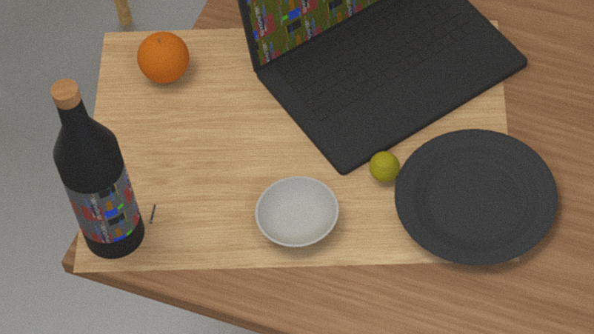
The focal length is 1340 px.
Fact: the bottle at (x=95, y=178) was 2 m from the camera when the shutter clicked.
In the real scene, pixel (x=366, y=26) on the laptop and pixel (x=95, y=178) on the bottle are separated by 0.6 m, point to point.
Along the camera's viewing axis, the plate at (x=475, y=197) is 2.2 m out.
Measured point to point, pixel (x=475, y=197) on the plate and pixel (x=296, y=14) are 0.5 m apart.
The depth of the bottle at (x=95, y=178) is 2 m.
